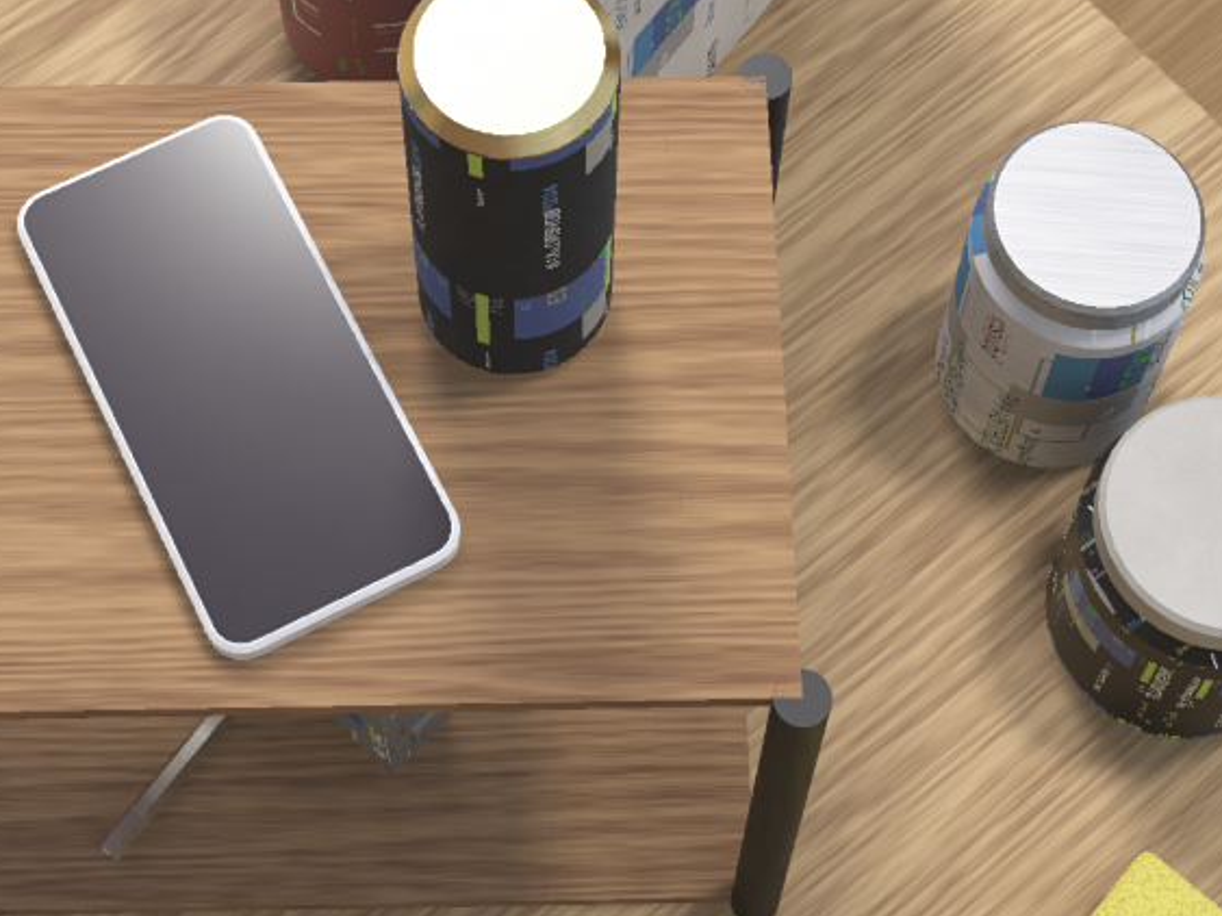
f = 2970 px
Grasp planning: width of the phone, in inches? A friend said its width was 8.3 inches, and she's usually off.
2.8 inches
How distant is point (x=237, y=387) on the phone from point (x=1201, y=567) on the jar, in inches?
It comes to 12 inches.
